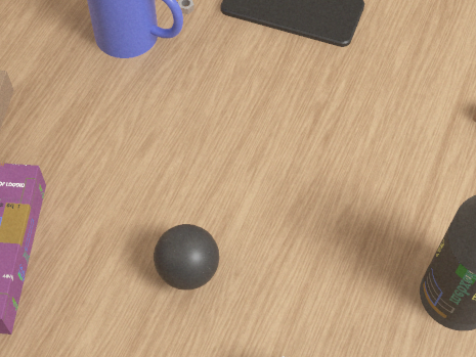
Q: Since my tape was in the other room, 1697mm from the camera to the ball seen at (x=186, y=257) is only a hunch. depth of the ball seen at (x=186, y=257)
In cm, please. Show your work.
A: True size ~ 5.4 cm
Opposite edges: (154, 257), (218, 257)
Size in pixels = 218 - 154 = 64 px
Focal length ~ 780 px
Depth = focal length * true size / size in pixels = 780 * 5.4 / 64 = 65.8 cm
